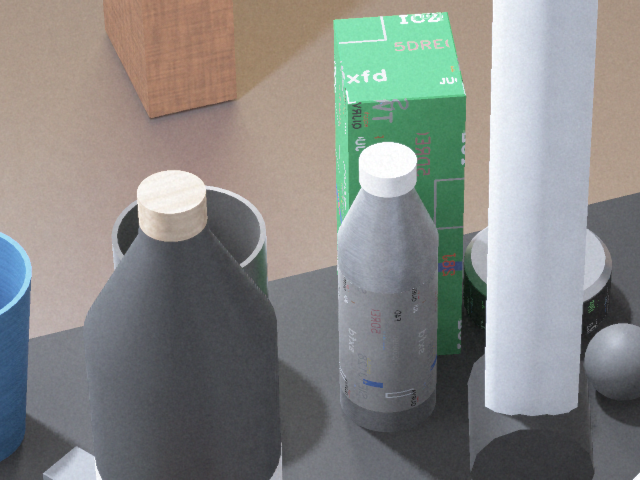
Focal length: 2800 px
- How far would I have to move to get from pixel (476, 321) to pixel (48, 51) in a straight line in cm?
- 181 cm.
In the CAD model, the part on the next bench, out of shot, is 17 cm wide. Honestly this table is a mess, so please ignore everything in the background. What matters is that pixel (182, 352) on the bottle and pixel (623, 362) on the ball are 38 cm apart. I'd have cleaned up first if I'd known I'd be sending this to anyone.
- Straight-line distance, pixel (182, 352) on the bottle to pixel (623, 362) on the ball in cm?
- 38 cm.
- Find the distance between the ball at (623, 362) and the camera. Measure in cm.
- 153 cm.
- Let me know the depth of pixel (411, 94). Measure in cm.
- 147 cm.
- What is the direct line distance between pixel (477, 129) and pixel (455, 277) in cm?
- 166 cm.
